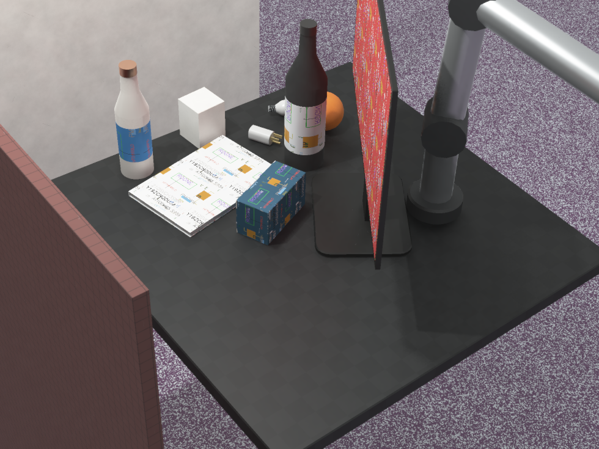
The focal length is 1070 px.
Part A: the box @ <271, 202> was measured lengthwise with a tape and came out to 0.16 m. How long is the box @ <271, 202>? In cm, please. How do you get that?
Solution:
True span ≈ 16.0 cm (your figure)
Answer: 16.0 cm
